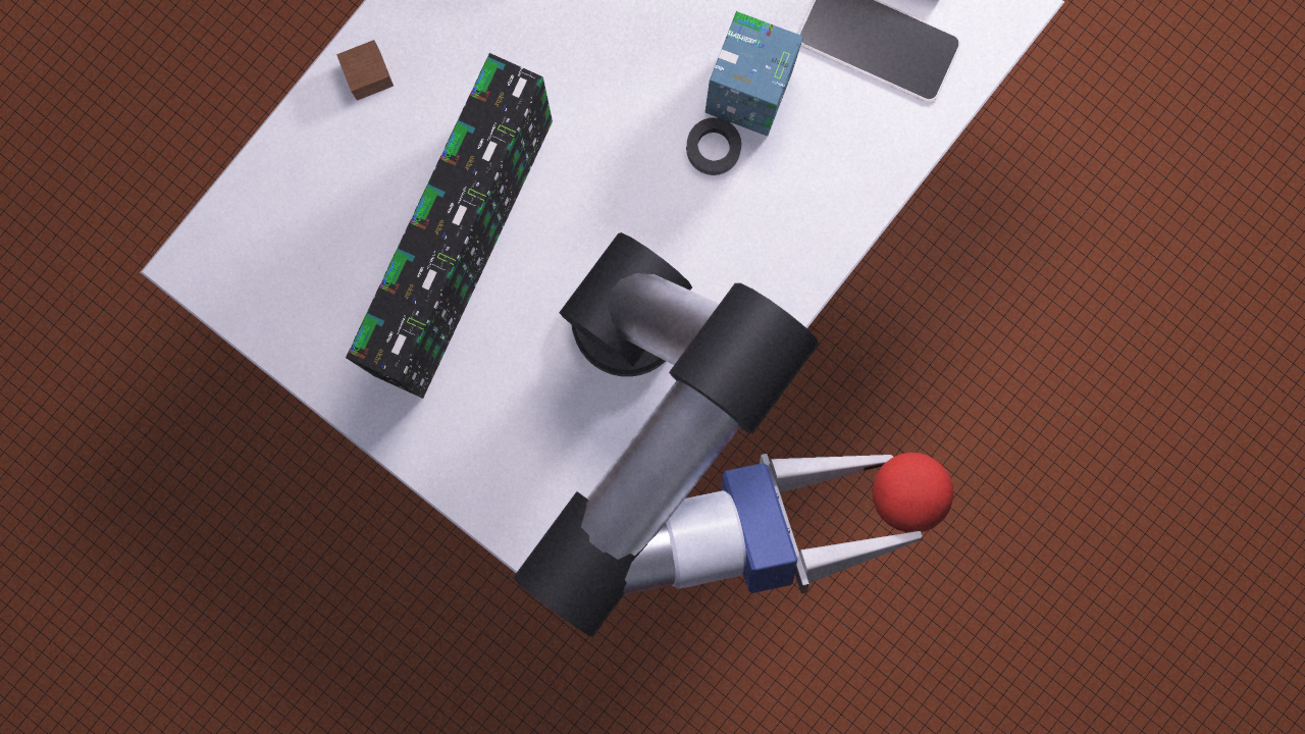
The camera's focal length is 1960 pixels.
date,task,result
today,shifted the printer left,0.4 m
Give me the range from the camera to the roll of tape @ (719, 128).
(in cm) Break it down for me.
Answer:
Actual span ≈ 5.3 cm
Opposite edges: (686, 146), (740, 146)
Span in the image = 740 - 686 = 54 px
Depth = focal length × actual span / span in the image = 1960 × 5.3 / 54 = 192.4 cm
